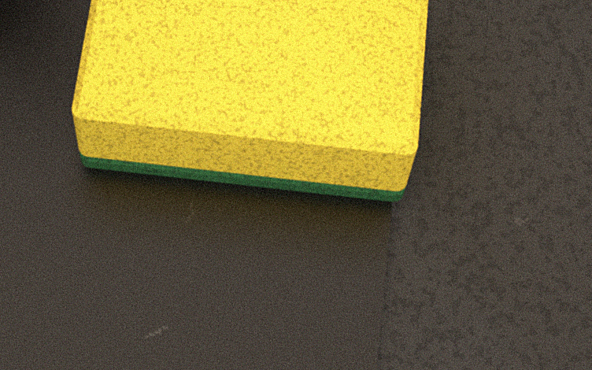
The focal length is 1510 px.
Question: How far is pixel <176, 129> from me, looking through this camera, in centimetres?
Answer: Close to 37.4 cm.

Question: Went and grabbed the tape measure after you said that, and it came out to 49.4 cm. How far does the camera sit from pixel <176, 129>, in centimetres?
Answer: It's 49.4 cm away.

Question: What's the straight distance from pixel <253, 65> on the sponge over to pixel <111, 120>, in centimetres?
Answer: 5.1 cm

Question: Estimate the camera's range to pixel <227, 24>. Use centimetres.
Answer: It's 50.8 cm away.

